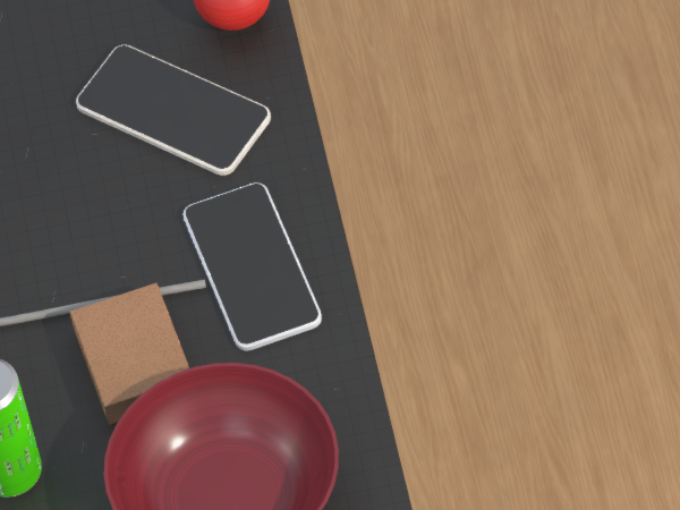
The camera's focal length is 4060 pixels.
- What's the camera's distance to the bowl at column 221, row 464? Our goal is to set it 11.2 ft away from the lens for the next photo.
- 10.7 ft
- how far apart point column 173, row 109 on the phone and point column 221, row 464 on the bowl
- 1.2 ft
